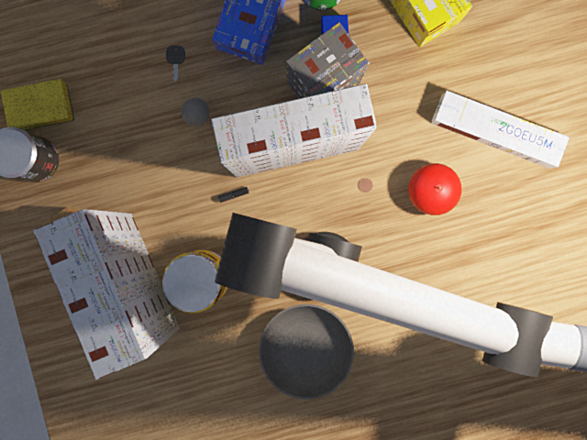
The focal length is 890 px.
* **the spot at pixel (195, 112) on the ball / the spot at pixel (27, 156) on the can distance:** 0.235 m
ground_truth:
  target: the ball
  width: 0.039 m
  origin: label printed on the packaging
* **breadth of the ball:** 0.039 m
